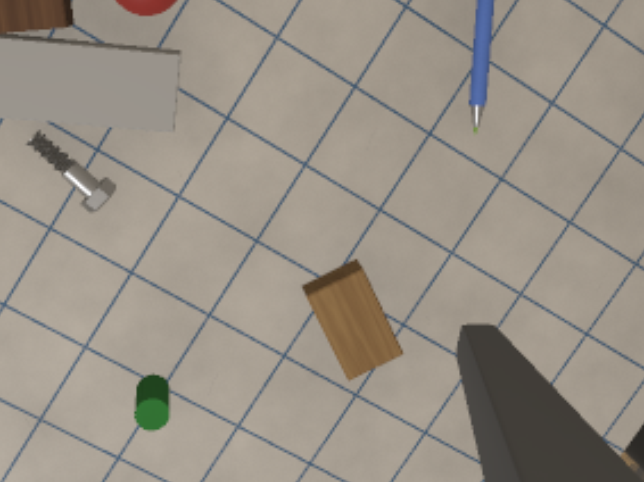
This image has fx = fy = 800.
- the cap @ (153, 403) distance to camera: 45.6 centimeters
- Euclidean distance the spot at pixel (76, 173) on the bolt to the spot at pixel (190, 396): 15.6 centimeters
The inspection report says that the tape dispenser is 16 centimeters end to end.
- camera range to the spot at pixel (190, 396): 49.2 centimeters
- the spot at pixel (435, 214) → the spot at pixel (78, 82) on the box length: 22.2 centimeters
